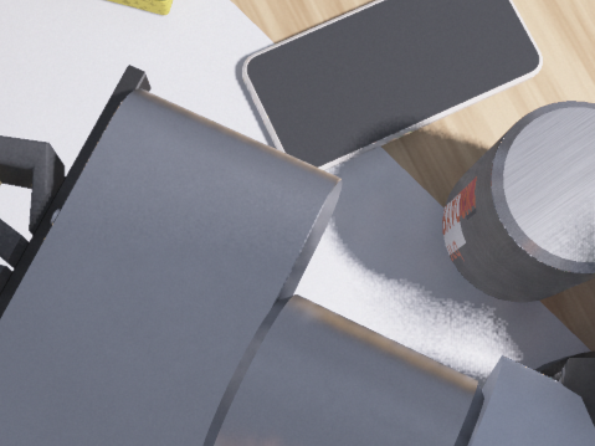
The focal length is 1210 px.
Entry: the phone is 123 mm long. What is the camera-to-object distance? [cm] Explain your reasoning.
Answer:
Physical size = 12.3 cm (given)
Edge pixels: (265, 123), (517, 11)
Size in pixels = √((517 - 265)² + (123 - 11)²) = 276 px
Depth = focal length · physical size / size in pixels = 1210 · 12.3 / 276 = 53.9 cm
